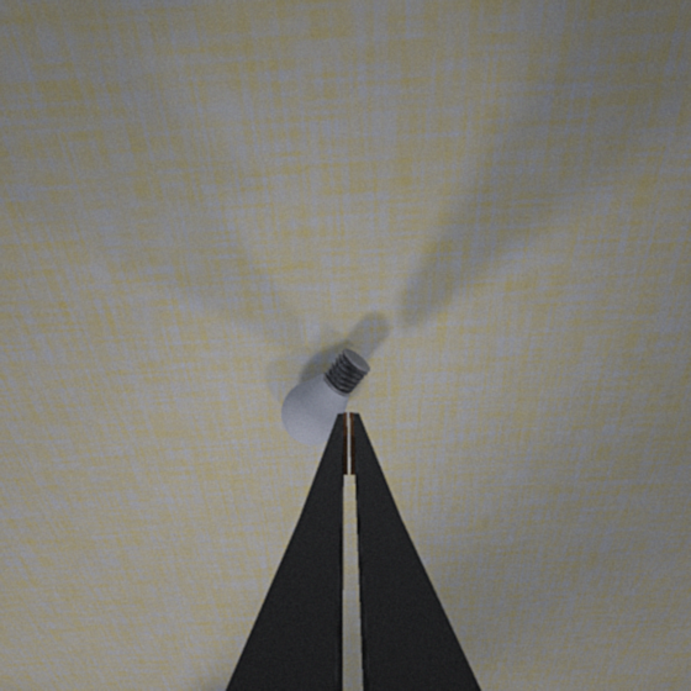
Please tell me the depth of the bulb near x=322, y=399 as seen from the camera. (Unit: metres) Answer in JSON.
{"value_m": 0.132}
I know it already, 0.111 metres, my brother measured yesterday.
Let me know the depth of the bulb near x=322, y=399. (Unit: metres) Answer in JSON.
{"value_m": 0.111}
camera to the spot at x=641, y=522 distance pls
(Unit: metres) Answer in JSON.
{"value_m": 0.165}
